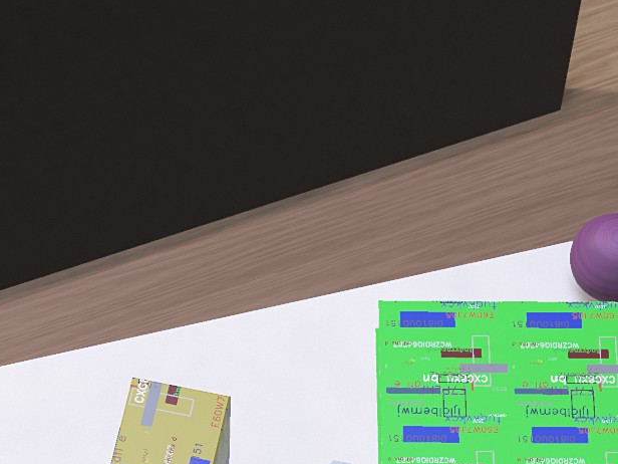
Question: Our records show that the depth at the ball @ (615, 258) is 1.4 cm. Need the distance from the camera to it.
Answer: That 1.4 cm doesn't fit this picture. I'd estimate 1.44 m.

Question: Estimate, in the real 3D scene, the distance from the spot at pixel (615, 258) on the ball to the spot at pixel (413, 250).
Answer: ~0.1 m

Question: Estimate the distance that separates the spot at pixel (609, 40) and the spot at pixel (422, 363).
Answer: Around 0.95 m, point to point.

